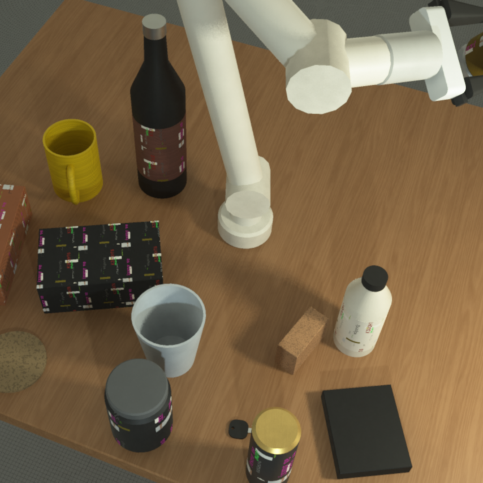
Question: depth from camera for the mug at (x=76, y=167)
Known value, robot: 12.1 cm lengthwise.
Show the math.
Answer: True size ≈ 12.1 cm (as stated)
Endpoints: (65, 119), (83, 201)
Apparent size = √((83 - 65)² + (201 - 119)²) = 84 px
Focal length ≈ 760 px
Distance from the camera = focal length × true size / apparent size = 760 × 12.1 / 84 = 109.5 cm
